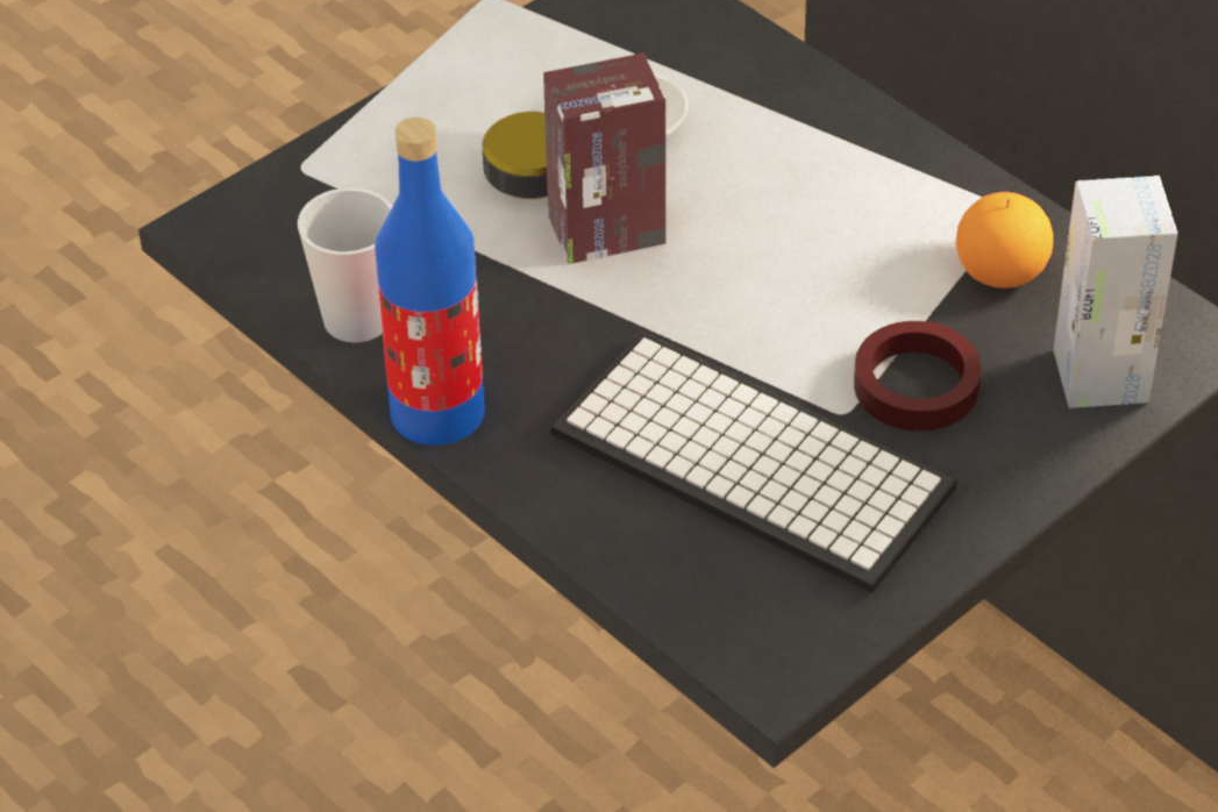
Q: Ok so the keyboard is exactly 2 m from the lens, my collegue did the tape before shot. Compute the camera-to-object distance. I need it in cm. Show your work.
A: Depth: about 200.0 cm (from the question)
Answer: 200.0 cm
